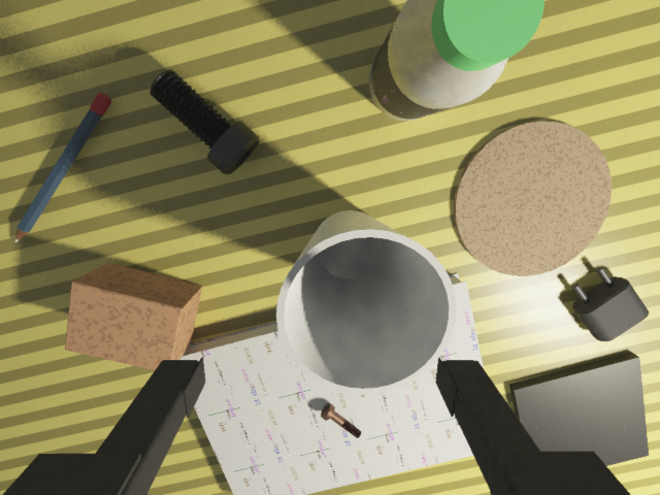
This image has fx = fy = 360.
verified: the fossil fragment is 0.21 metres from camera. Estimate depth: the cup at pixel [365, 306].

It's 0.216 metres away.

